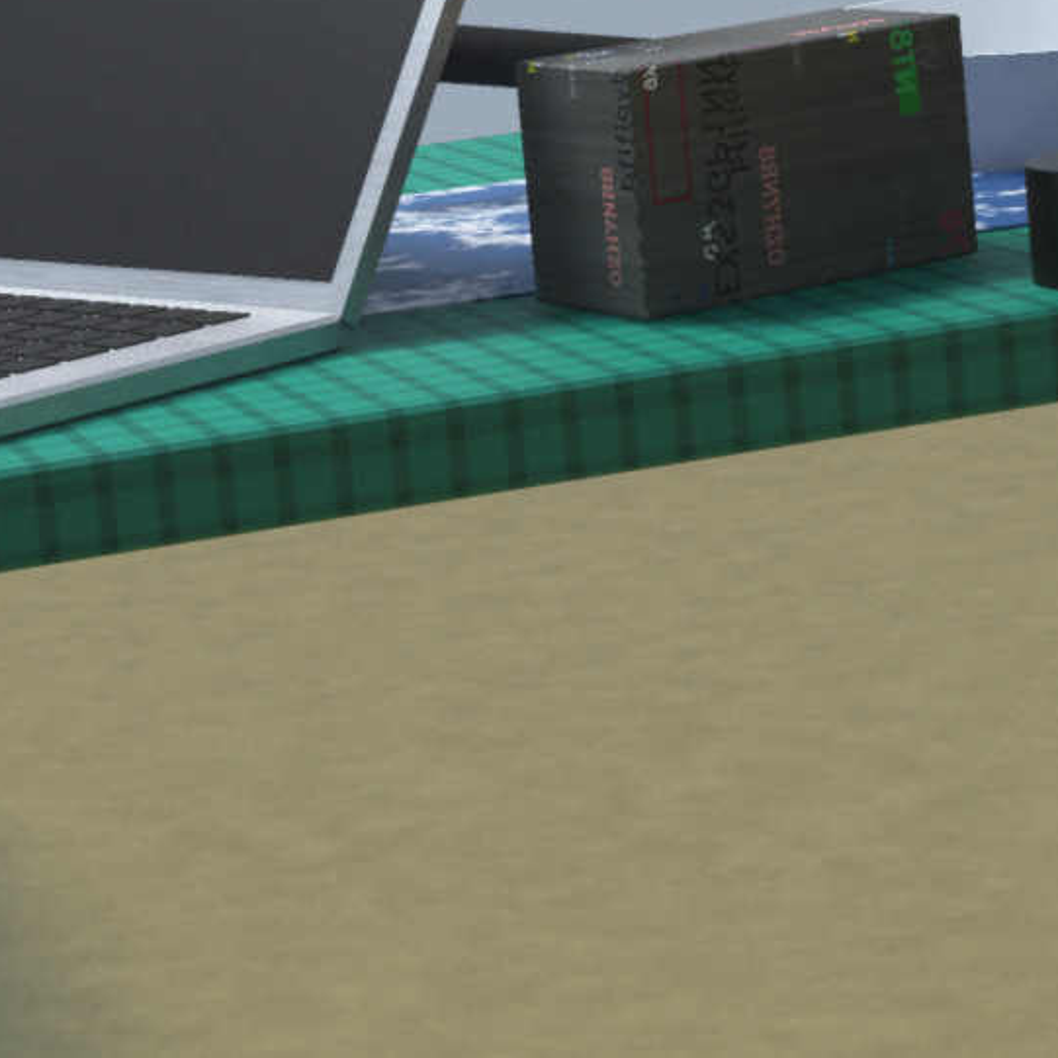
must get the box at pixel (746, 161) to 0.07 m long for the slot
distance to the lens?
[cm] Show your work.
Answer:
Physical size: about 14.2 cm
Edge pixels: (528, 200), (967, 127)
Apparent size = sqrt((967 - 528)^2 + (200 - 127)^2) = 445 px
Focal length: about 4270 px
Distance from the camera = focal length * physical size / apparent size = 4270 * 14.2 / 445 = 136.3 cm
